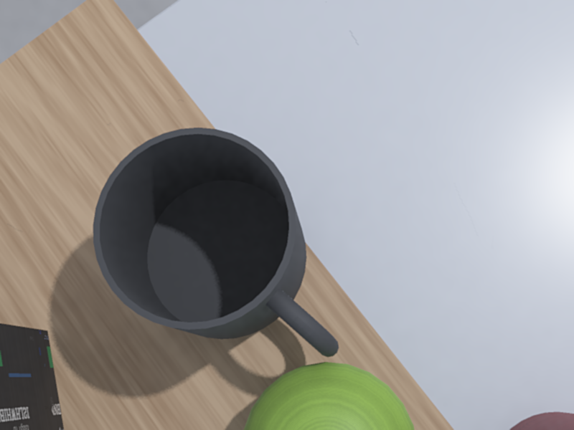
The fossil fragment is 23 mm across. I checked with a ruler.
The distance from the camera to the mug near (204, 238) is 458 mm.
